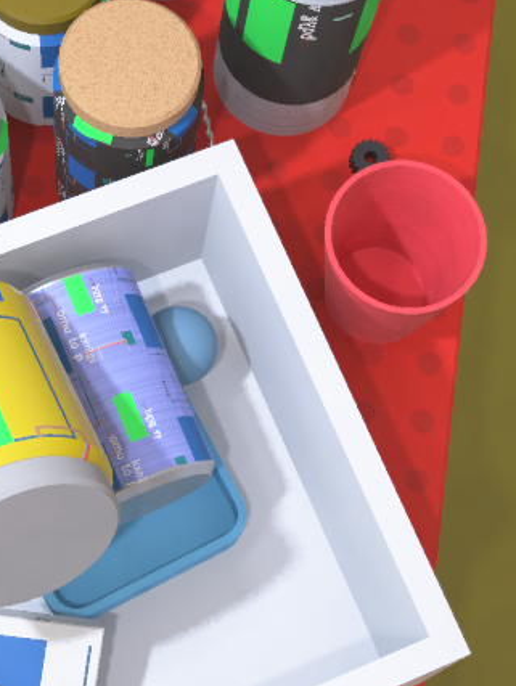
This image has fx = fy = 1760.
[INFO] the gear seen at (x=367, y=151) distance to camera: 37.5 inches.
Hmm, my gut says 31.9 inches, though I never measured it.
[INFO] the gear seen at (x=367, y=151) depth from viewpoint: 37.5 inches.
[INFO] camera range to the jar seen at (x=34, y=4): 33 inches.
